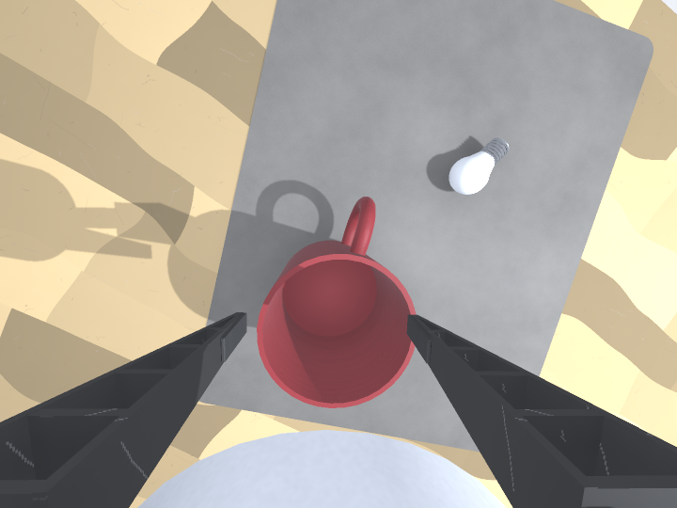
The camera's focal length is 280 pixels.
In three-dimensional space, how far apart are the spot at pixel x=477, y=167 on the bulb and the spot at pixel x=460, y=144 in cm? about 3.9cm
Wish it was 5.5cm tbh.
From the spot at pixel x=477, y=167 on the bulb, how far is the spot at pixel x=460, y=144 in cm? about 3.9cm
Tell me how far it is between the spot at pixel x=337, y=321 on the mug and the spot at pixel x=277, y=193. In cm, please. about 12.3cm
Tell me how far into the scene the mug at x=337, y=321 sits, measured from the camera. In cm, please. about 24.8cm
